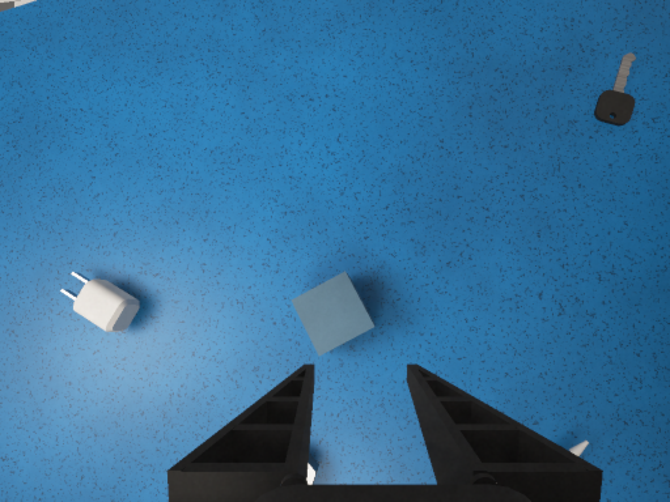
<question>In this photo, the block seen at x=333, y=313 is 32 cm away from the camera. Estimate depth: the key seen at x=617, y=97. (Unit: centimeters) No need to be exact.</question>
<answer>36 cm</answer>
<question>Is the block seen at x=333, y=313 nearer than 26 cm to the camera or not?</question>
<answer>no</answer>
